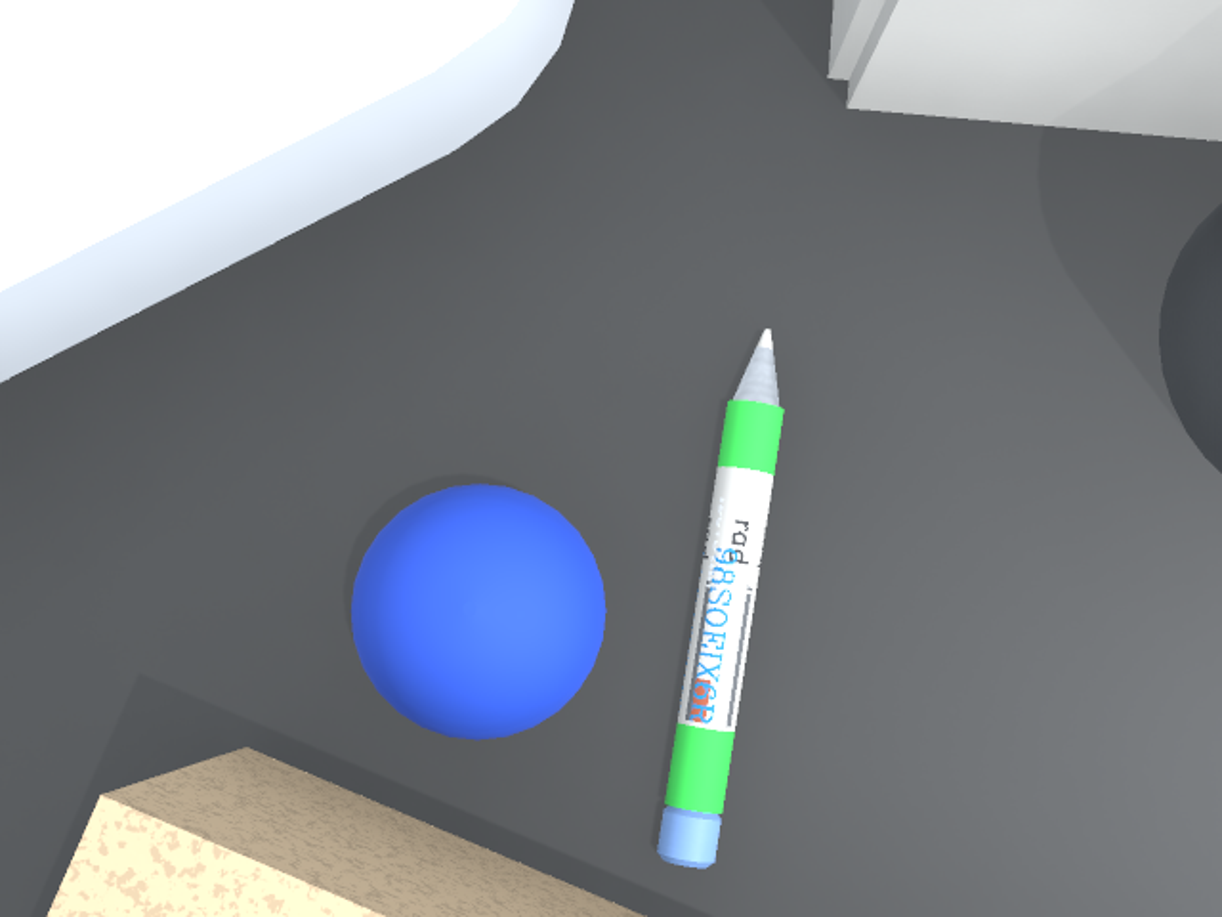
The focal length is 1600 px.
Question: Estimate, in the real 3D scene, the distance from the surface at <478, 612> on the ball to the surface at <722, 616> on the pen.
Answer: 4.6 centimetres

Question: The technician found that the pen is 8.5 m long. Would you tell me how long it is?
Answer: Roughly 8.5 centimetres. The 8.5 m figure must have the wrong number or unit.

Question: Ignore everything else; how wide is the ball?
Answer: 3.6 centimetres

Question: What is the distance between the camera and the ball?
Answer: 22 centimetres

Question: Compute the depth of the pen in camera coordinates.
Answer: 24.9 centimetres

